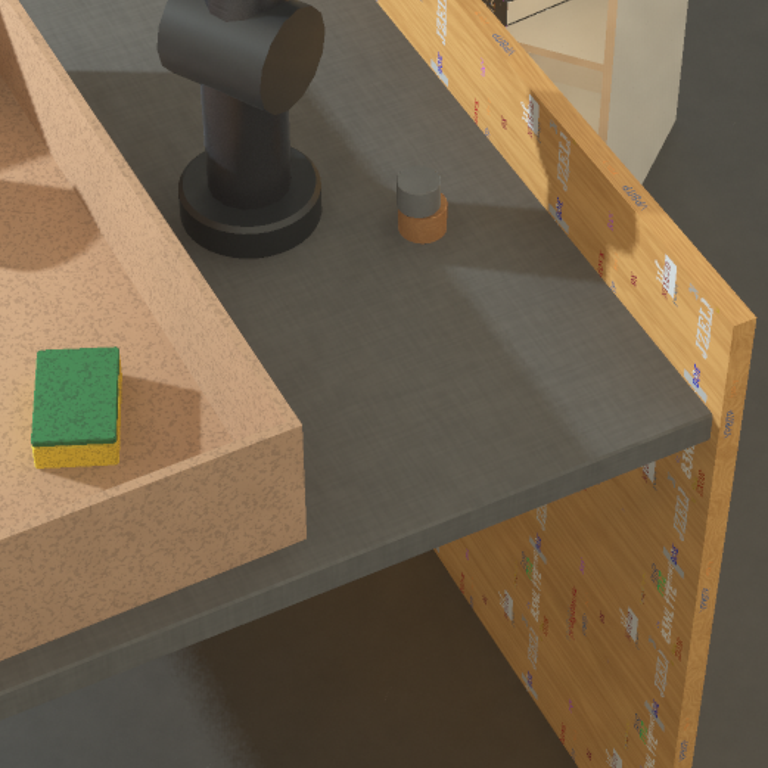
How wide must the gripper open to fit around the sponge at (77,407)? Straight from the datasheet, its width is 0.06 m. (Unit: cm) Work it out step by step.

Physical span = 6.0 cm, as given
No estimate is needed, so the answer is 6.0 cm.
